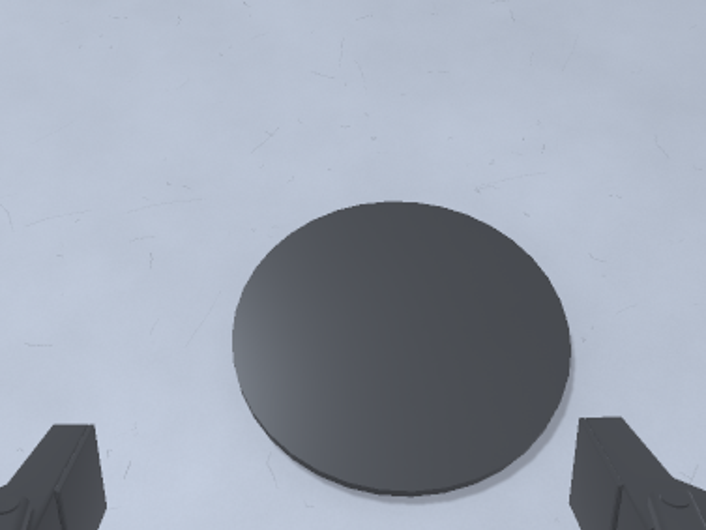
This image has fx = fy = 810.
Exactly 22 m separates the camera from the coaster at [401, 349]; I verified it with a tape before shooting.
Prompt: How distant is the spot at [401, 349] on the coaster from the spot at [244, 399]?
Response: 4.6 centimeters

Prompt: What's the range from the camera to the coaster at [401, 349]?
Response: About 22.5 centimeters, going by the photo. Is 22 m a typo?

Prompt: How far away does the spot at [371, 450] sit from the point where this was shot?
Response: 20.7 centimeters

